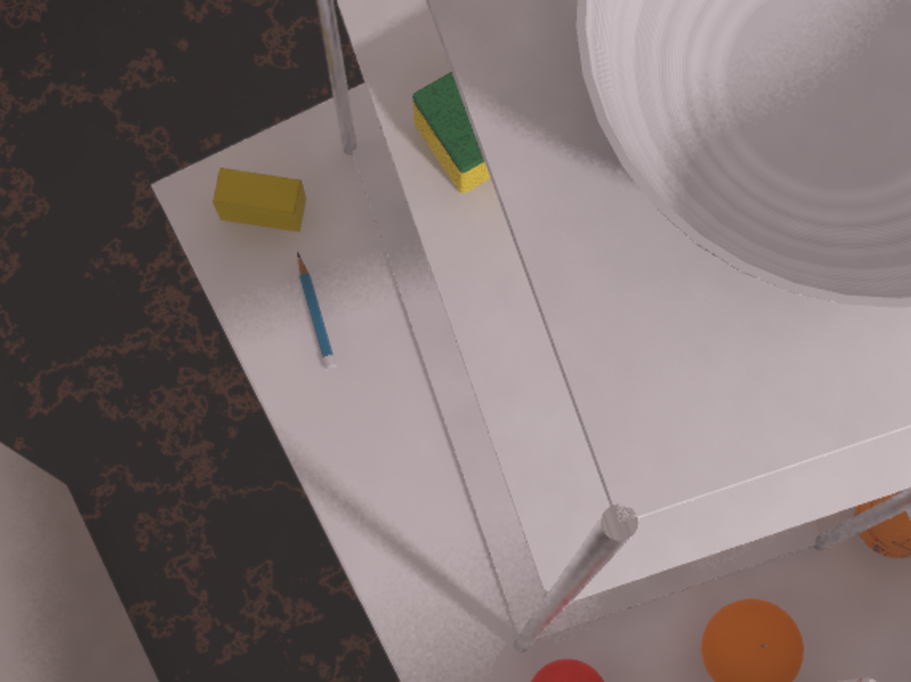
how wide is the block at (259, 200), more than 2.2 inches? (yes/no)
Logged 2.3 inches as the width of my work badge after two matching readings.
No
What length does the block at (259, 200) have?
2.9 inches
